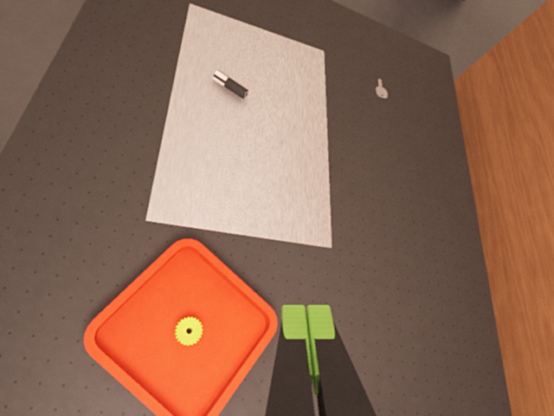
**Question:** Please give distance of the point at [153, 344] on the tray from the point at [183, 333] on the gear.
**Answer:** Roughly 2.9 cm.

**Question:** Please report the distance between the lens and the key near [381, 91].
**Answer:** Roughly 57.9 cm.

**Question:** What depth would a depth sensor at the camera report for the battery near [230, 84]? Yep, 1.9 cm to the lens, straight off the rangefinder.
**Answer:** About 45.2 cm, going by the photo. Is 1.9 cm a typo?

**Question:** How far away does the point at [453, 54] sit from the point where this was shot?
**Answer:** Roughly 195.9 cm.

